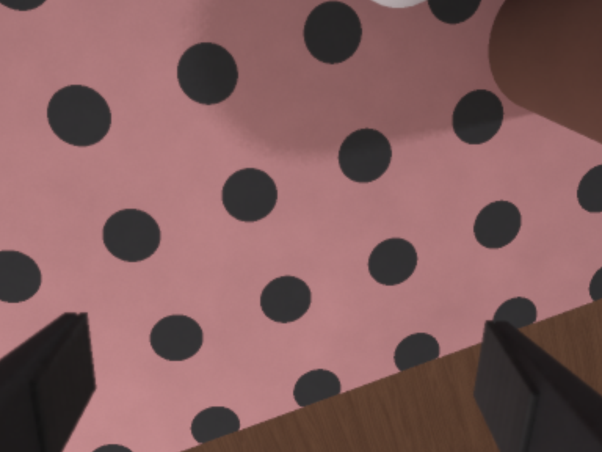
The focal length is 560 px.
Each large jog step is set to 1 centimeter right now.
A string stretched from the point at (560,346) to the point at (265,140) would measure 128.5 centimeters.
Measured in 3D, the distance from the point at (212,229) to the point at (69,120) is 6.6 centimeters.
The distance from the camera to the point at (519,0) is 19.8 centimeters.
